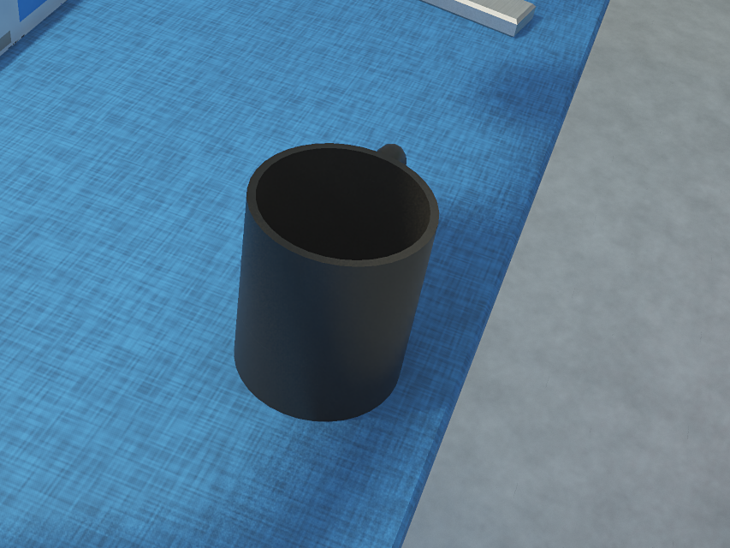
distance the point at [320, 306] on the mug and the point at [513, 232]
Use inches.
6.4 in
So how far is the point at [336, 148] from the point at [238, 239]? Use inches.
3.6 in
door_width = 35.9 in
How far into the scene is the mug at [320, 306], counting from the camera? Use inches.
12.6 in
